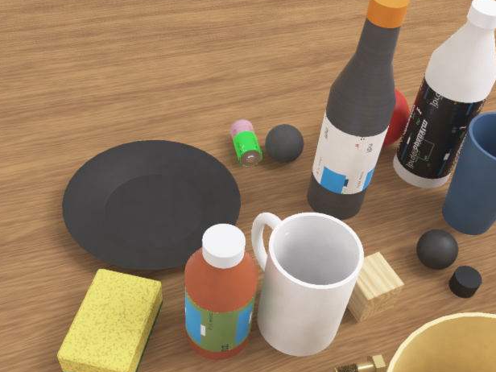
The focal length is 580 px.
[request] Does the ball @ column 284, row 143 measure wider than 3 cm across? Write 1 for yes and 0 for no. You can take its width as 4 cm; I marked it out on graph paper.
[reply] 1
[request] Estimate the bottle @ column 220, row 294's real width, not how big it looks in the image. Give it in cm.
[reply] 5
